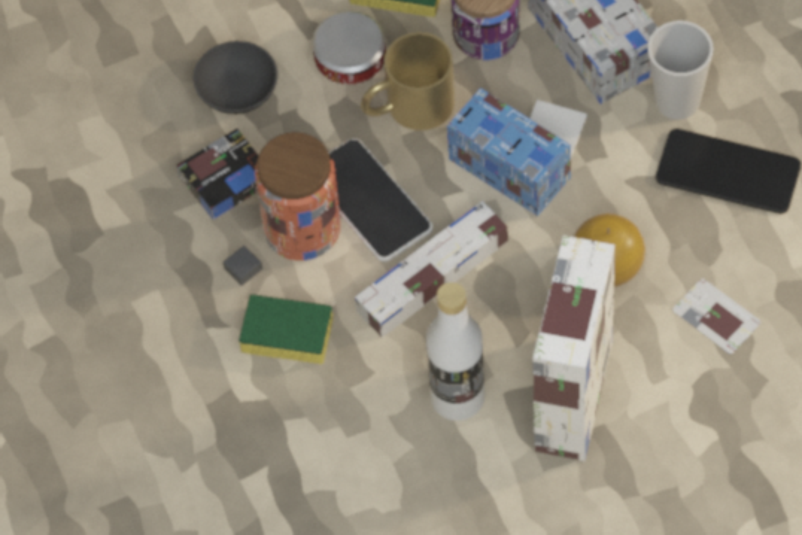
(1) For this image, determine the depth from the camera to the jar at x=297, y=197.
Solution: I'd estimate 12.2 feet.
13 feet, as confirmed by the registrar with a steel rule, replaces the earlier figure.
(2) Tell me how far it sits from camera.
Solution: The depth is 13 feet.
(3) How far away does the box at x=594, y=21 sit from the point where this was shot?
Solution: That's 13.7 feet.
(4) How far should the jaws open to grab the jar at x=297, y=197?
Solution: 0.3 feet
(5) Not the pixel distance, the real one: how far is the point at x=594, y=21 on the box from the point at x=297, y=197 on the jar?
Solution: 1.5 feet
